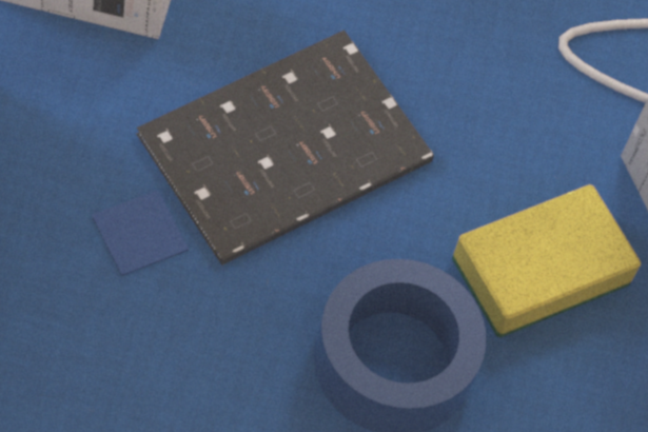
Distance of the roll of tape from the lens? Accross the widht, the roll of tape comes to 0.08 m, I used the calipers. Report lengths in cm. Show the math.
Actual span: about 8.0 cm (your figure)
Opposite edges: (322, 314), (473, 379)
Apparent span = sqrt((473 - 322)^2 + (379 - 314)^2) = 164 px
Focal length: about 2250 px
Depth = focal length * actual span / apparent span = 2250 * 8.0 / 164 = 109.8 cm
